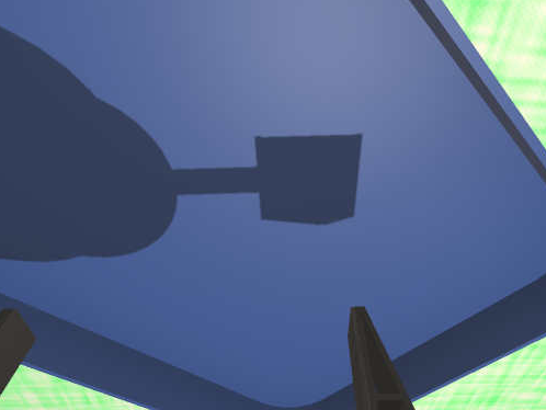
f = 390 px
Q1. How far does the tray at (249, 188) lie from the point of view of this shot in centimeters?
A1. 15.7 centimeters

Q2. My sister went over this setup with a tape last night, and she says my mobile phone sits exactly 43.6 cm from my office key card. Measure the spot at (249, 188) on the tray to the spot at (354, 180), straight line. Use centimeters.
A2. 4.2 centimeters

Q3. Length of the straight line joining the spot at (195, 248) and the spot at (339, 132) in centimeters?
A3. 8 centimeters

